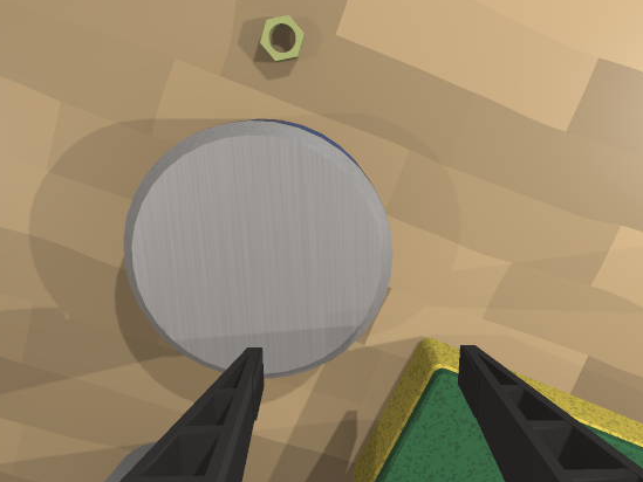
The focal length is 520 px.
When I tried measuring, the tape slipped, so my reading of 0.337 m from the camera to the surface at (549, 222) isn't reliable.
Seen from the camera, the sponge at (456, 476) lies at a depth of 0.184 m.
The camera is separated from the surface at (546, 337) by 0.205 m.
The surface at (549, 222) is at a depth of 0.194 m.
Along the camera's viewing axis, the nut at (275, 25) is 0.172 m out.
